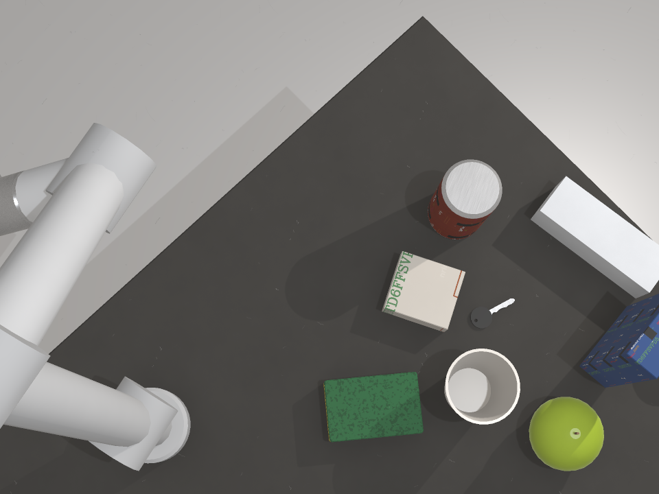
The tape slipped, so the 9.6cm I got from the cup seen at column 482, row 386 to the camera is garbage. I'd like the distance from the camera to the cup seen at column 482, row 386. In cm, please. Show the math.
Real size ≈ 8.1 cm
Endpoints: (455, 359), (509, 413)
Size in the image = sqrt((509 - 455)^2 + (413 - 359)^2) = 76 px
Focal length ≈ 990 px
Distance from the camera = focal length * real size / size in the image = 990 * 8.1 / 76 = 105.5 cm
